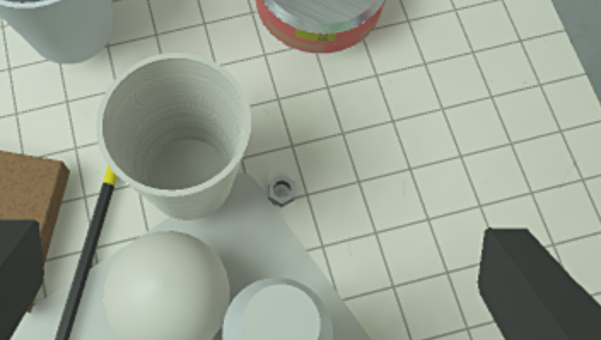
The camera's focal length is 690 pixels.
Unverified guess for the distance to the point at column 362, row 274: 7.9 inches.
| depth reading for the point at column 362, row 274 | 16.1 inches |
